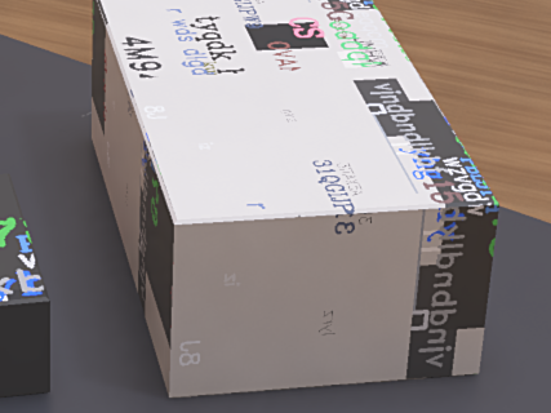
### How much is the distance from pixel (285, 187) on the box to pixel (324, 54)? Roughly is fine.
8cm

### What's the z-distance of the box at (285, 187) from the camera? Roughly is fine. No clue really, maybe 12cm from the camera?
50cm

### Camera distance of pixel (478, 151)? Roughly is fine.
64cm

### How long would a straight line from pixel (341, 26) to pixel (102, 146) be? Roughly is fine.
8cm

